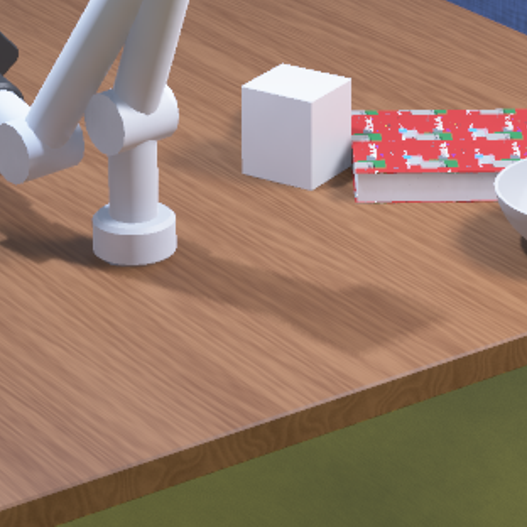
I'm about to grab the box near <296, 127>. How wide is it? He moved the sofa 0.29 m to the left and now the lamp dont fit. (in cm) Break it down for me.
Depth ≈ 238.6 cm
Edge pixels: (242, 127), (350, 127)
Span in pixels = 350 − 242 = 108 px
Focal length ≈ 2670 px
Real span = depth × span in pixels / focal length = 238.6 × 108 / 2670 = 9.7 cm
